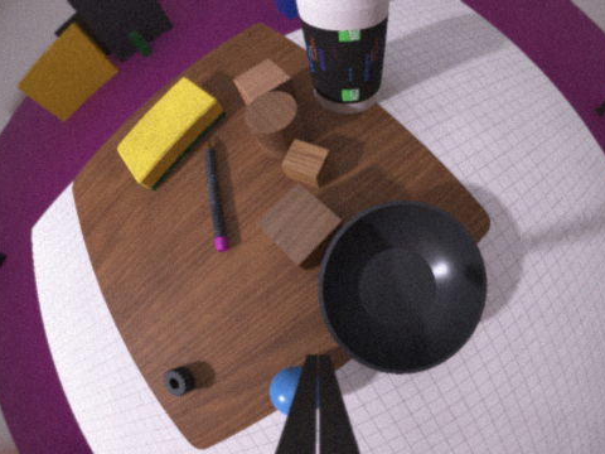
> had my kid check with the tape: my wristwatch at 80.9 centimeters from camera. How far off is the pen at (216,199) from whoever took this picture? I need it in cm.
22.9 centimeters.
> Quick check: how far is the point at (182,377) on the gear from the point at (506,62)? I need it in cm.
48.8 centimeters.
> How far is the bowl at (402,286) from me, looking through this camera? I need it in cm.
19.3 centimeters.
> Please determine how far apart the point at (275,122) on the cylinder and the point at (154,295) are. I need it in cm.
19 centimeters.
